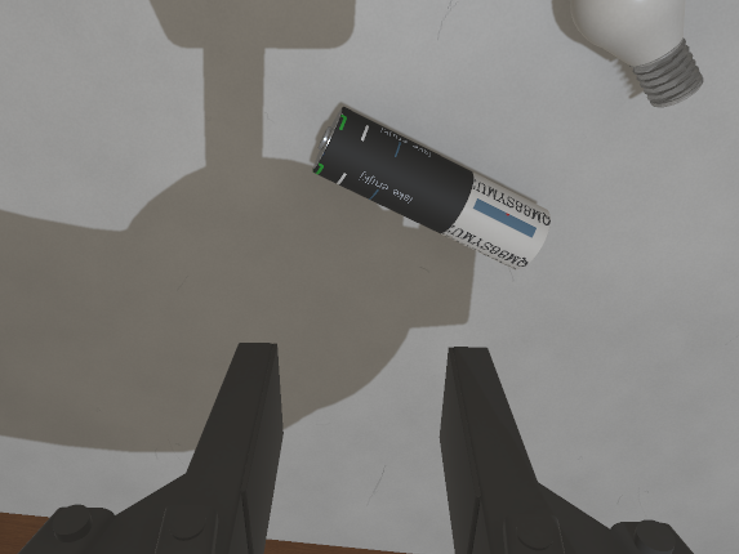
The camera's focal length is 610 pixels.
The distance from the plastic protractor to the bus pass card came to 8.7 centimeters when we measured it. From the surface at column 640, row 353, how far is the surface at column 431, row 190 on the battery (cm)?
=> My estimate is 11cm.
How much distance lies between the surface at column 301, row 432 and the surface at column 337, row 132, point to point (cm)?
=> It comes to 13.4cm.
